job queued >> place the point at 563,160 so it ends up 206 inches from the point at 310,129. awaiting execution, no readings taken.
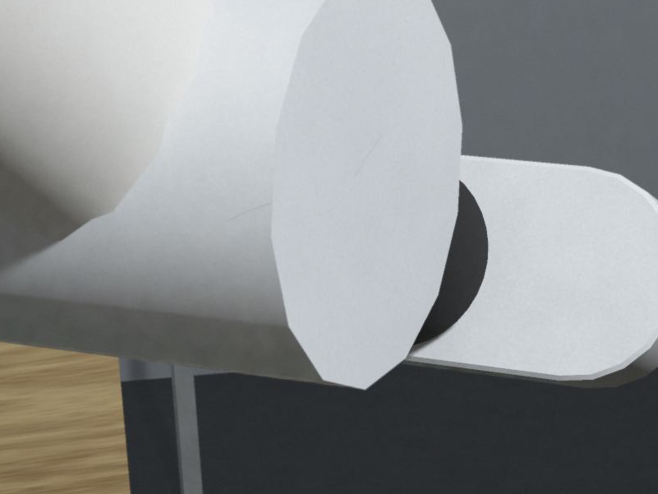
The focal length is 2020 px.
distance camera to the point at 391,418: 150 inches
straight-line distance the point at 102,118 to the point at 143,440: 137 inches
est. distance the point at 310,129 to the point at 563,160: 148 inches
